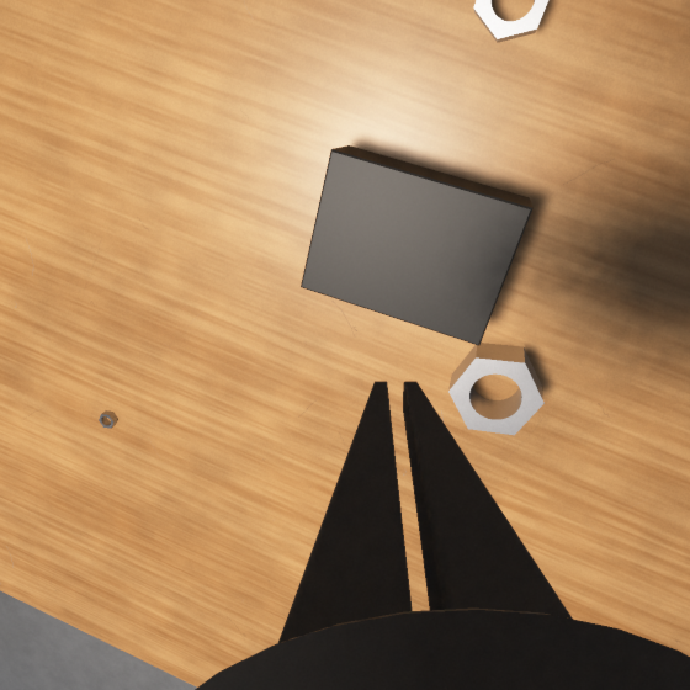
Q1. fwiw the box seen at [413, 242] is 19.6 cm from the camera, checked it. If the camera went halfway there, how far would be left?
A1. 9.8 cm

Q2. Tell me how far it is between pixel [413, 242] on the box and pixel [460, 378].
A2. 5.9 cm

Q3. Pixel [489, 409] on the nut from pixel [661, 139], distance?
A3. 11.4 cm

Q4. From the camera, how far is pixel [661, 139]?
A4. 18.9 cm

